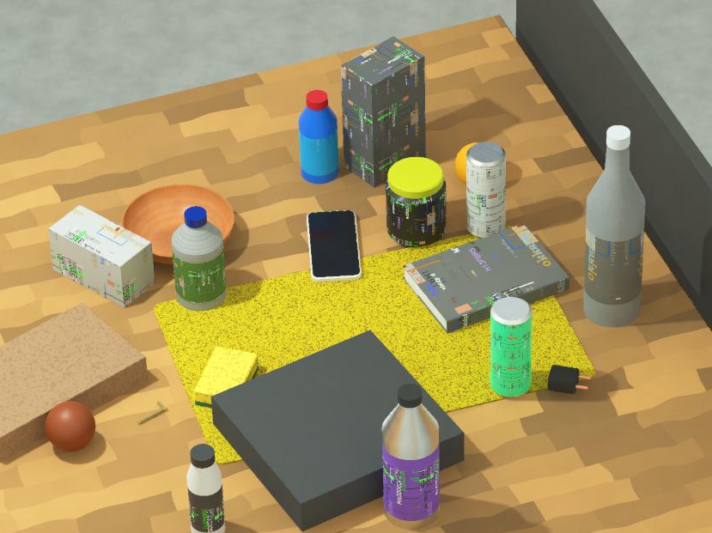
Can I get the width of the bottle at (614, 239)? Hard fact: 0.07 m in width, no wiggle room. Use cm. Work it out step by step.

Real size: about 7.0 cm (given)
Answer: 7.0 cm
